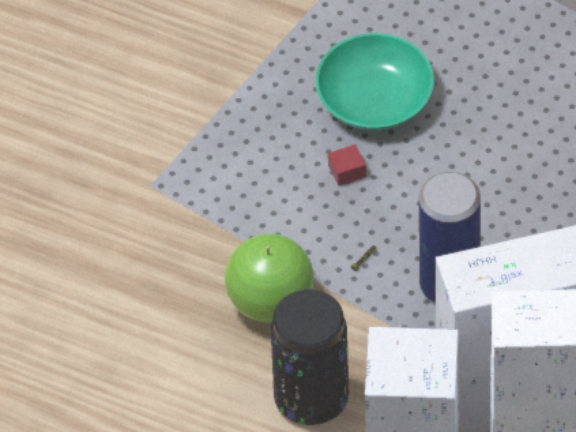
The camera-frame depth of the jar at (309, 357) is 4.68 m.
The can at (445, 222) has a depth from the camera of 4.73 m.
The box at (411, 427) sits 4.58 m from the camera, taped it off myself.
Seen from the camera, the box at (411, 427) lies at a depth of 4.58 m.
